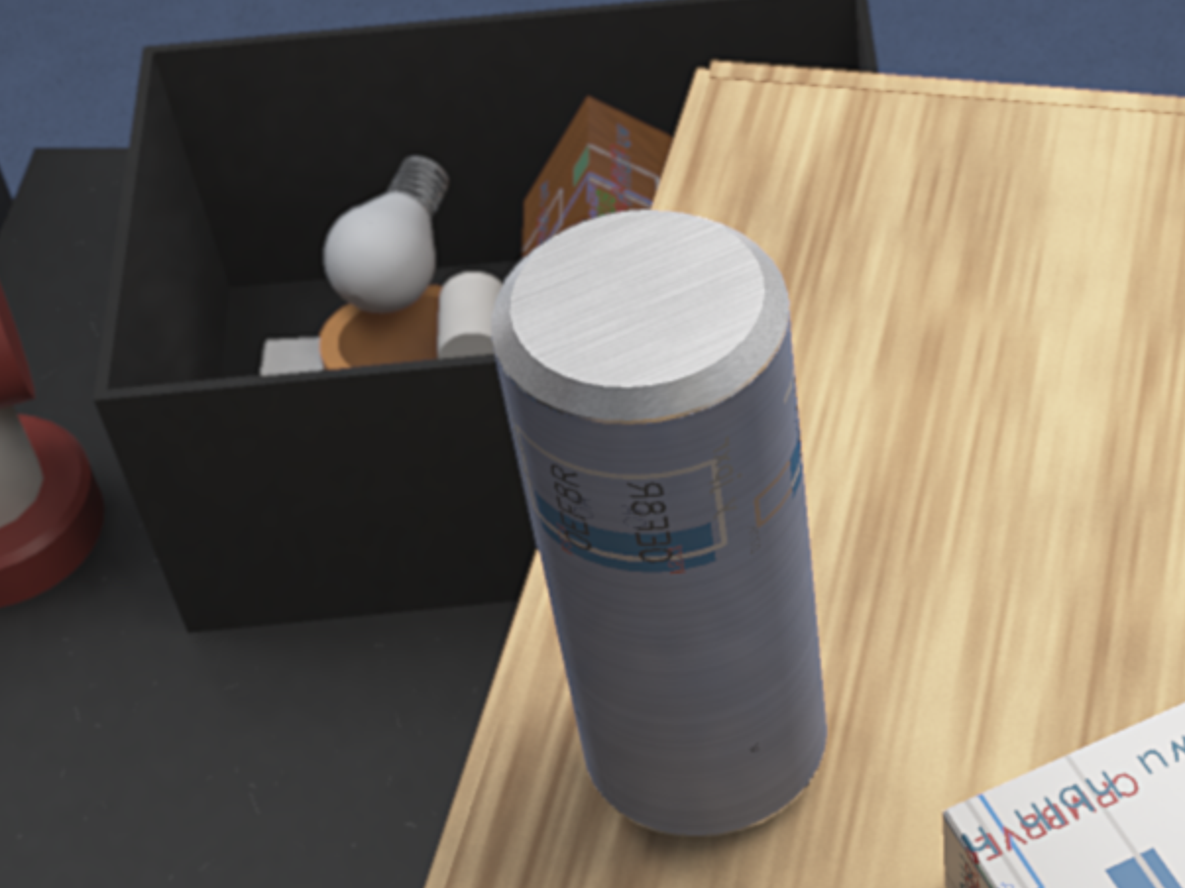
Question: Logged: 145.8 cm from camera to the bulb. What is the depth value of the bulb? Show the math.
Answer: Depth ≈ 145.8 cm (your figure)
There's nothing to calculate: the depth is 145.8 cm.
